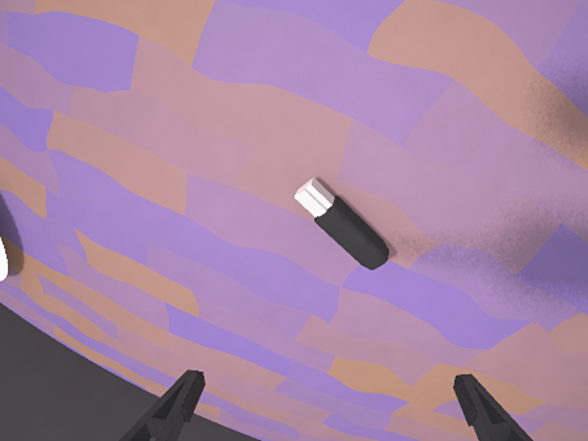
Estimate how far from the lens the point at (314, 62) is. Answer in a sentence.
The z-distance from the camera to the point at (314, 62) is 158 mm.
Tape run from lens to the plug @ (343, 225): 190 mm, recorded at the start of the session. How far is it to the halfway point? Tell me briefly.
Going by the figure you gave, it's 95 mm.
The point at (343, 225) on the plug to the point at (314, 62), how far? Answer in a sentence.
The direct distance between the point at (343, 225) on the plug and the point at (314, 62) works out to 78 mm.
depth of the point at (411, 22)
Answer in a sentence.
Measured from the camera, the point at (411, 22) is 139 mm away.
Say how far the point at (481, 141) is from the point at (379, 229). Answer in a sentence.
Measured point to point, the point at (481, 141) and the point at (379, 229) are 71 mm apart.
